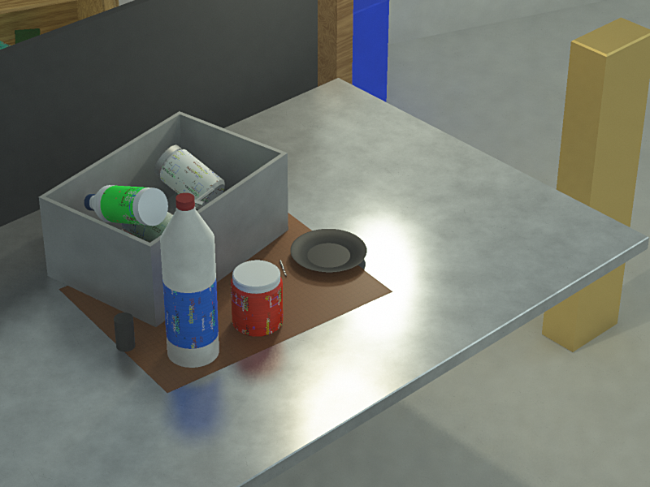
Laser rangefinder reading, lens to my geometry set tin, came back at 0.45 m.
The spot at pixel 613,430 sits 3.95 m from the camera.
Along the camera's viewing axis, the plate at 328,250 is 3 m out.
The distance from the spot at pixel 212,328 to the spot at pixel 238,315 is 0.09 m.
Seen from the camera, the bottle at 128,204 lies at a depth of 2.77 m.
